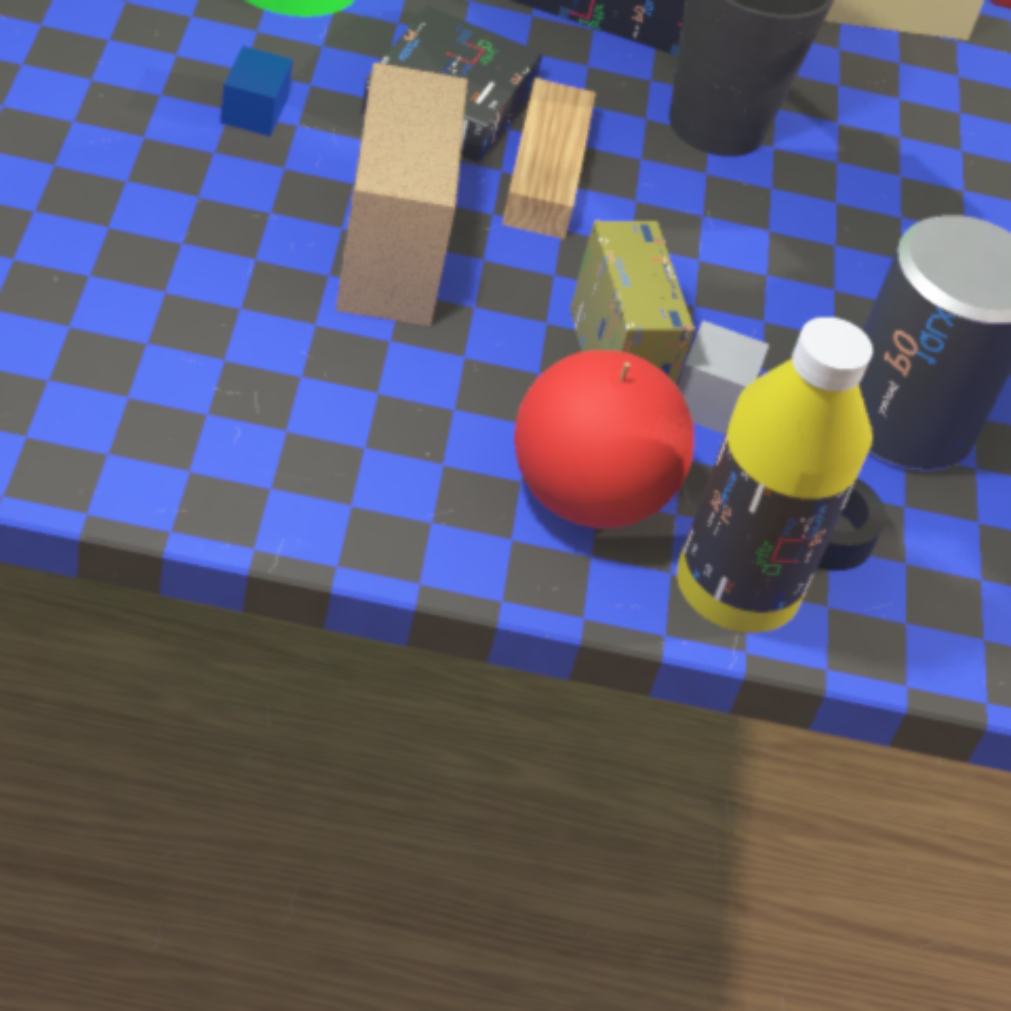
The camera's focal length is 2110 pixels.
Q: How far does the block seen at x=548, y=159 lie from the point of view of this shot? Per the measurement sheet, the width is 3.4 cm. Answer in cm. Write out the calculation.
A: Actual size = 3.4 cm (your figure)
Edges: (518, 151), (580, 165)
Size in pixels = sqrt((580 - 518)**2 + (165 - 151)**2) = 64 px
Distance = focal length * actual size / size in pixels = 2110 * 3.4 / 64 = 112.1 cm
